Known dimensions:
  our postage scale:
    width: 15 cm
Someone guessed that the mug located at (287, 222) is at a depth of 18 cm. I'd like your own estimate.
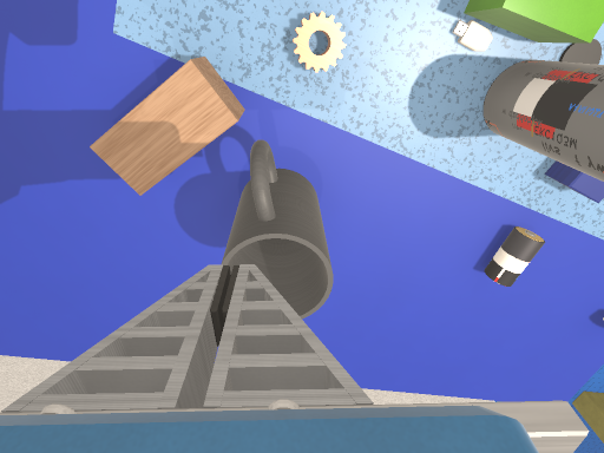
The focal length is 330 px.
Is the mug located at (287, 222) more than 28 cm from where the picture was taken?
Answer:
No.
